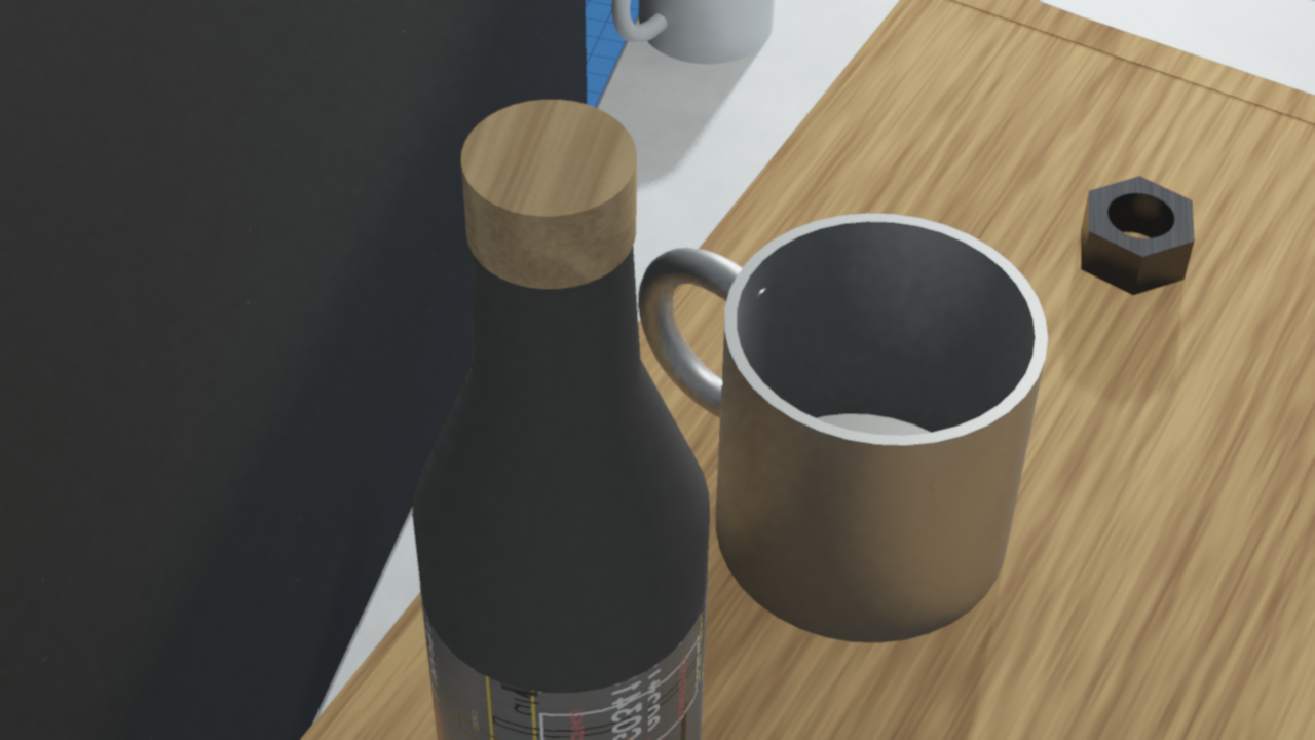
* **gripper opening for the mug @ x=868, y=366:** 0.087 metres
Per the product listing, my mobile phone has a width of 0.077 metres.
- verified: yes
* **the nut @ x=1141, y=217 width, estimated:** 0.034 metres
